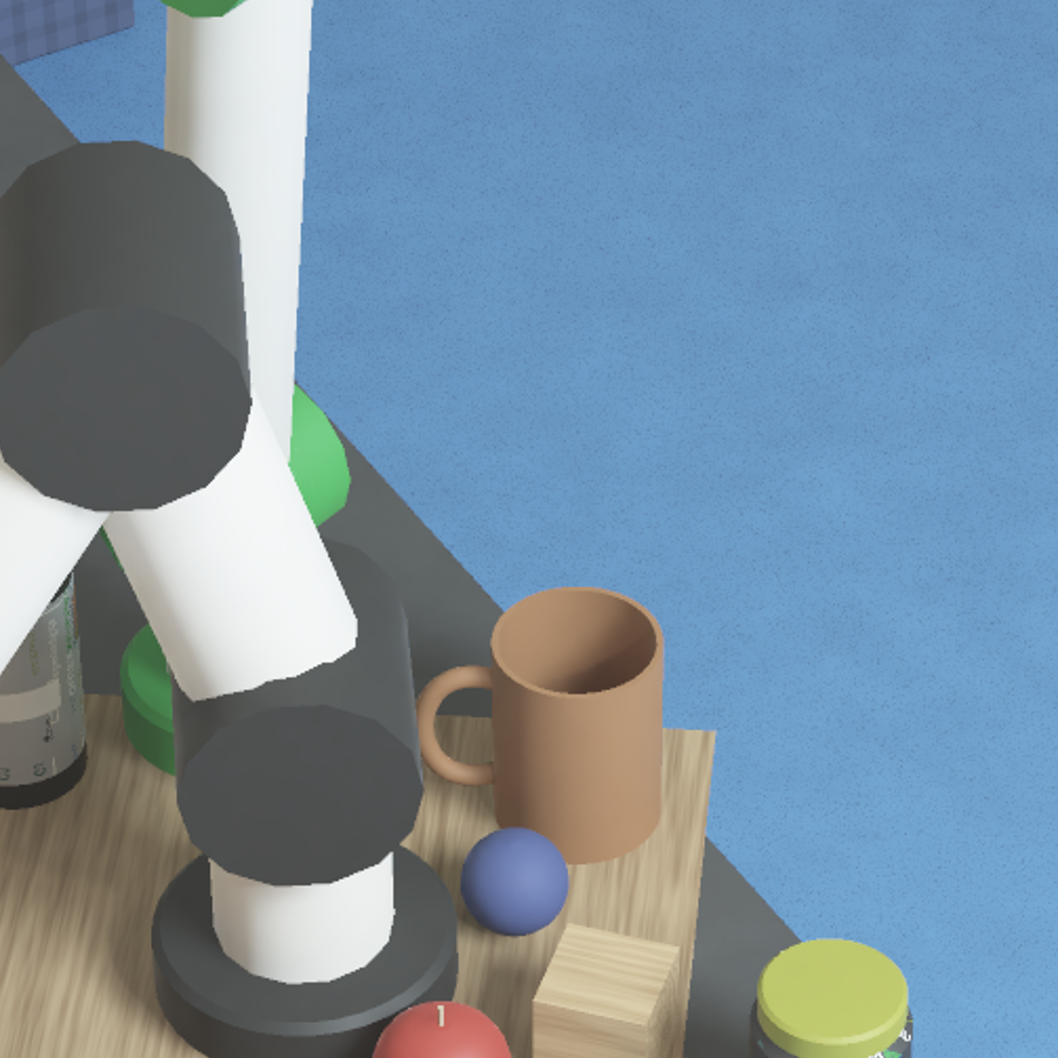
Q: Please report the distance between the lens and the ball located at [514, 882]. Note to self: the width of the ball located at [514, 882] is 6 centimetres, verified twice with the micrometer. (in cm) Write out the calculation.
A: True size: about 6.0 cm (given)
Endpoints: (461, 881), (566, 881)
Apparent size = 566 - 461 = 105 px
Focal length: about 5210 px
Depth = focal length * true size / apparent size = 5210 * 6.0 / 105 = 297.7 cm
